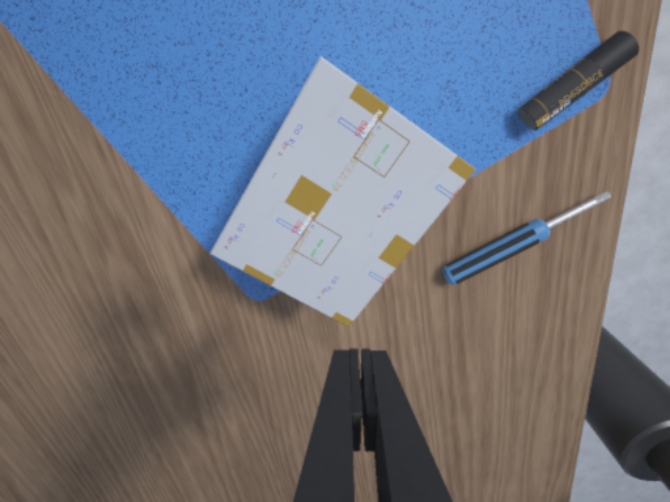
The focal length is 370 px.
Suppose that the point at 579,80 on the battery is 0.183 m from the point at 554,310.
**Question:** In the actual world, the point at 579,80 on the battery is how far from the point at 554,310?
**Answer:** 0.183 m

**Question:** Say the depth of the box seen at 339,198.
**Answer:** 0.175 m

